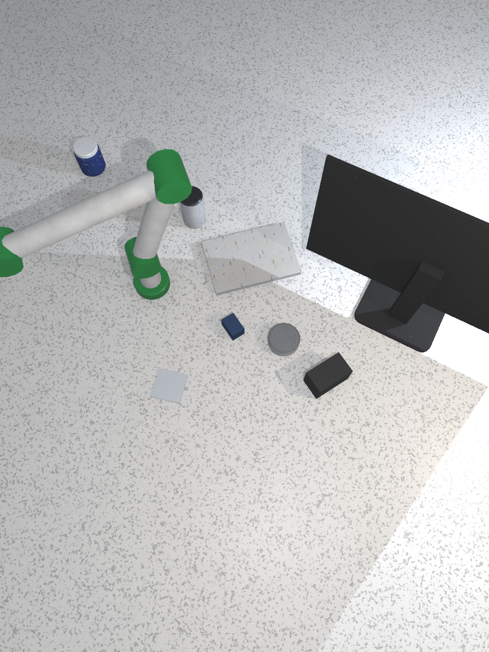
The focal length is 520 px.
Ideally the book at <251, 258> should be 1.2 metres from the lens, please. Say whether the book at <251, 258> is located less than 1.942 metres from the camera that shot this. Yes.
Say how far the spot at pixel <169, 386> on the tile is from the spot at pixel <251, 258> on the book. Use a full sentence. Between the spot at pixel <169, 386> on the tile and the spot at pixel <251, 258> on the book, the distance is 0.427 metres.
